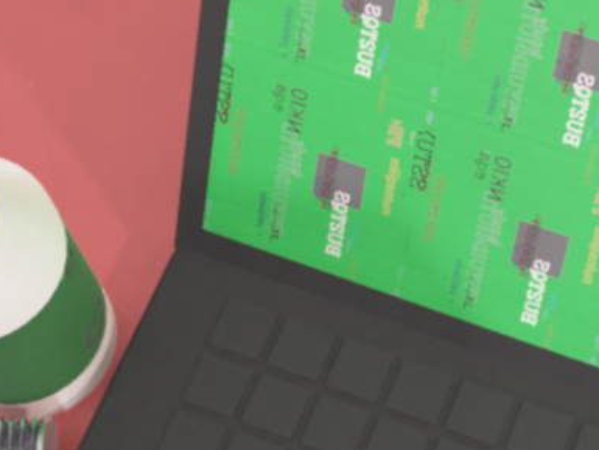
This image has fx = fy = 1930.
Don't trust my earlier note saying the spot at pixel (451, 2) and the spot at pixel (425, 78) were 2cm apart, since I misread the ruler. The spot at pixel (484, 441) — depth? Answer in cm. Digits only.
56.4
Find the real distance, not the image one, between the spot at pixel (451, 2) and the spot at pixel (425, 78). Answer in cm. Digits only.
2.6
